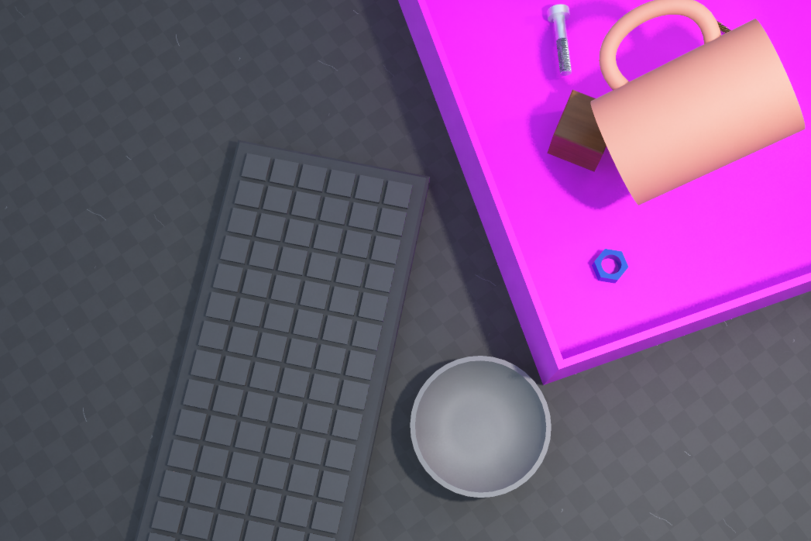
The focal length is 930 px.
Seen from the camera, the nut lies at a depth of 603 millimetres.
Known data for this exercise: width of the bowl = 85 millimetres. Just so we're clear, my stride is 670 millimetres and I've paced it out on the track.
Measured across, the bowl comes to 85 millimetres.
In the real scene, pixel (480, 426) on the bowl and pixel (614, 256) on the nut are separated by 139 millimetres, point to point.
